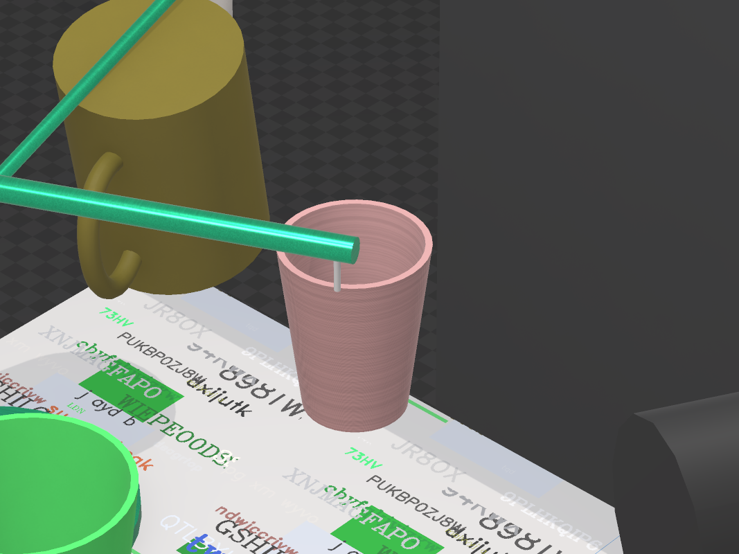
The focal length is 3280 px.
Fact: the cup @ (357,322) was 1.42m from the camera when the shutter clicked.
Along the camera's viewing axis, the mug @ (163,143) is 1.5m out.
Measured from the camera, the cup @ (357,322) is 1.42m away.
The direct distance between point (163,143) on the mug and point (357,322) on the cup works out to 0.14m.
